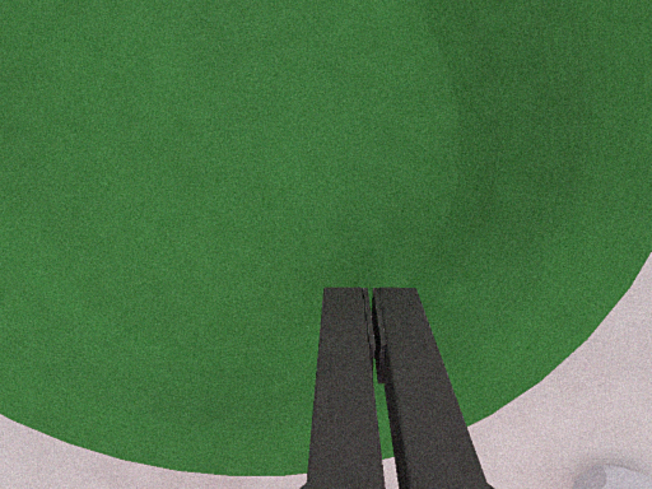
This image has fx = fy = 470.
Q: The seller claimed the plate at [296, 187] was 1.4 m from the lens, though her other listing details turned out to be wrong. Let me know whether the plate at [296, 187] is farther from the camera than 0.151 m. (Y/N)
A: N
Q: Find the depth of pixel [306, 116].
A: roughly 0.095 m
